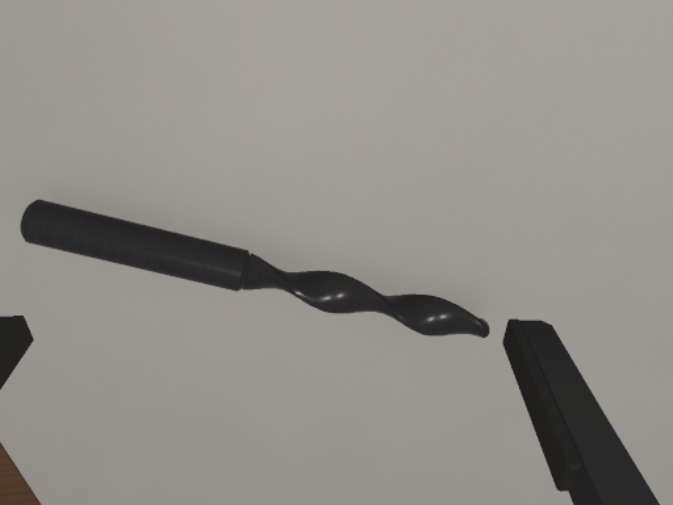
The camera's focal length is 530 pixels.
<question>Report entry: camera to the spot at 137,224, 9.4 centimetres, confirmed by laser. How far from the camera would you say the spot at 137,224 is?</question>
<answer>9.4 centimetres</answer>
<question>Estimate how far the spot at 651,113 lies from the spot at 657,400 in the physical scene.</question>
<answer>7 centimetres</answer>
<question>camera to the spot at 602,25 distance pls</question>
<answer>7.9 centimetres</answer>
